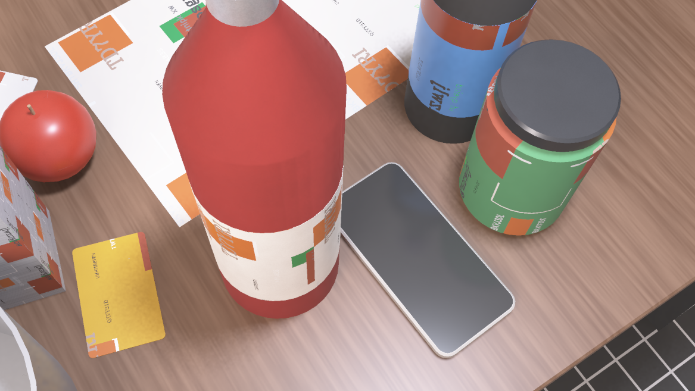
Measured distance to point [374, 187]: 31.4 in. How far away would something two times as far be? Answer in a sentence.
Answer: That would be 62.8 in.
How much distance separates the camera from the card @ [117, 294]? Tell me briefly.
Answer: Depth: 29.5 in.
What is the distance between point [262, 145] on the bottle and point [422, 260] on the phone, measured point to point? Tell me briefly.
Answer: Straight line: 13.3 in.
